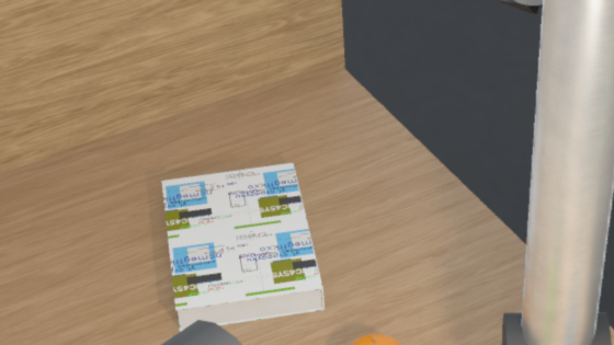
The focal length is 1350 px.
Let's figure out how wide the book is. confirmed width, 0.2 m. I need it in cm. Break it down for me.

Physical size = 20.0 cm, as given
No estimate is needed, so the answer is 20.0 cm.
